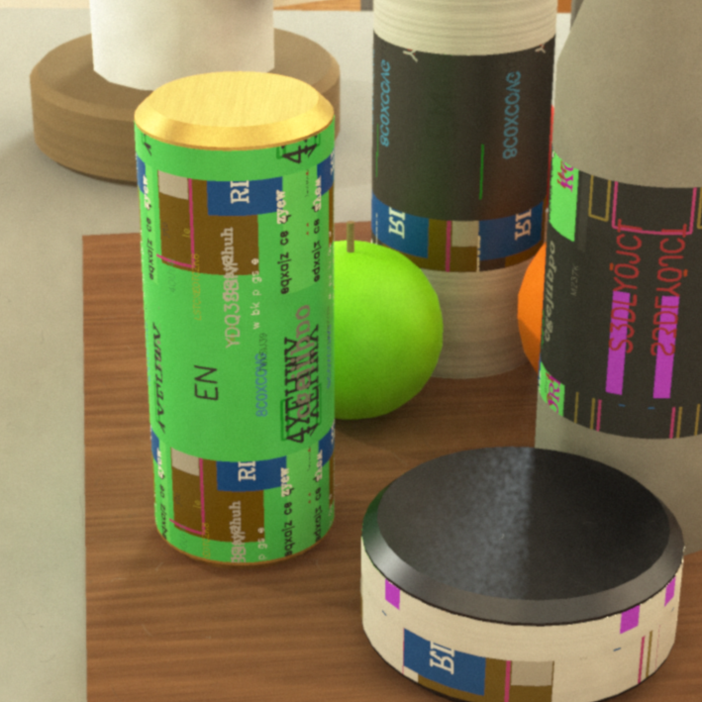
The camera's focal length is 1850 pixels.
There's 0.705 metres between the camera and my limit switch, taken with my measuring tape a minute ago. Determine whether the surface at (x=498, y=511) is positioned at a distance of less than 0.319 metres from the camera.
no
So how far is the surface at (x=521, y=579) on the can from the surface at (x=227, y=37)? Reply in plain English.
roughly 0.401 metres
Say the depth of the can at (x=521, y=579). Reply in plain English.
0.464 metres or so.
